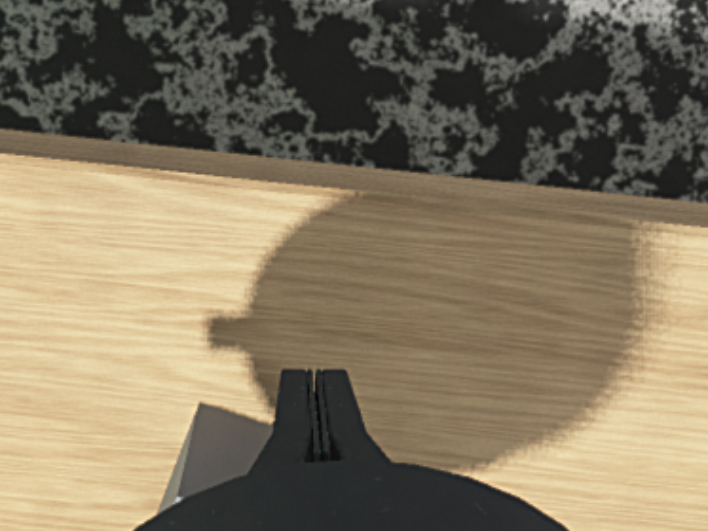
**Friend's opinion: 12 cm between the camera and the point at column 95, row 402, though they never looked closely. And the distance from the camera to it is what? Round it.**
23 cm

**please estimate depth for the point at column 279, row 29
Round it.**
95 cm

